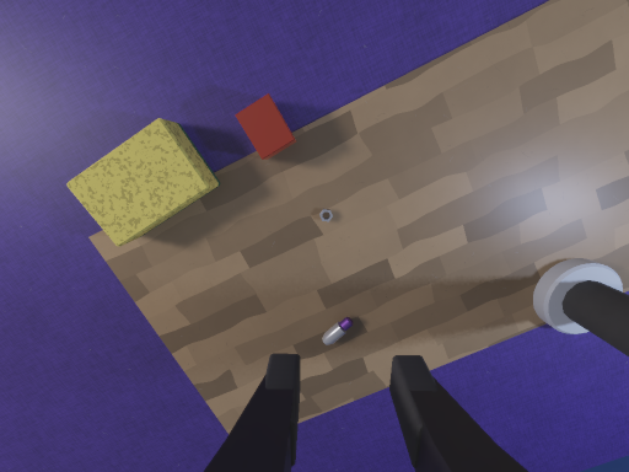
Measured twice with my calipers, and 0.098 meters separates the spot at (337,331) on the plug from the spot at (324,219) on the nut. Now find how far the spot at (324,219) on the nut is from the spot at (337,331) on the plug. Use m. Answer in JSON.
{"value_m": 0.098}
